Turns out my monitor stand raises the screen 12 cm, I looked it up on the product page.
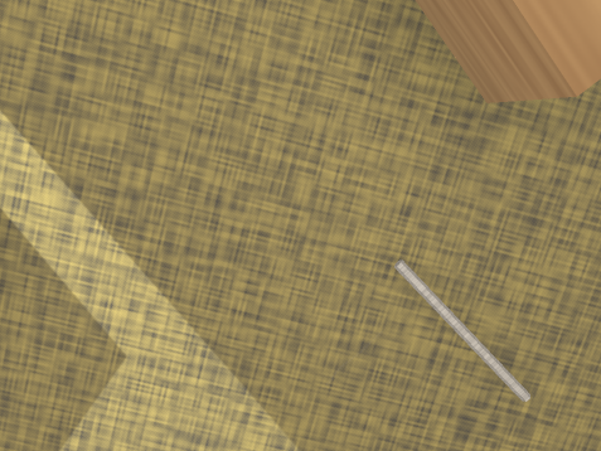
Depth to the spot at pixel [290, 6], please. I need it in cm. 20 cm
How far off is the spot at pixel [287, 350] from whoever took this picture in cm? 22 cm
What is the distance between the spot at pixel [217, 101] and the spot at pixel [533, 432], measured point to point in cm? 16 cm
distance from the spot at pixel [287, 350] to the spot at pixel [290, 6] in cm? 11 cm
